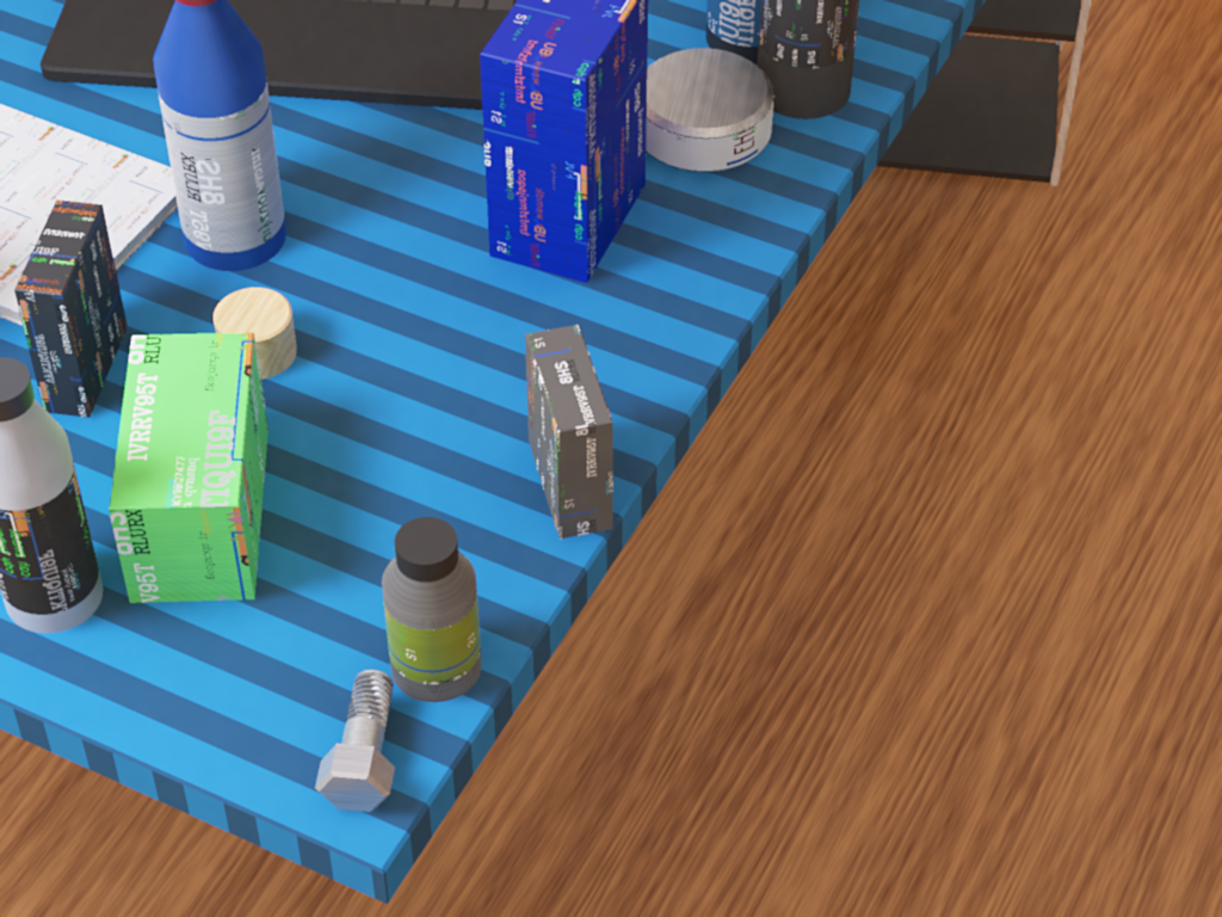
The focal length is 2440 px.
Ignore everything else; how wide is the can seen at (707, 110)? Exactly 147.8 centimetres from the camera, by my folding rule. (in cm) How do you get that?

Distance = 147.8 cm (given)
Opposite edges: (647, 109), (773, 111)
Span in pixels = sqrt((773 - 647)^2 + (111 - 109)^2) = 126 px
True span = distance * span in pixels / focal length = 147.8 * 126 / 2440 = 7.6 cm
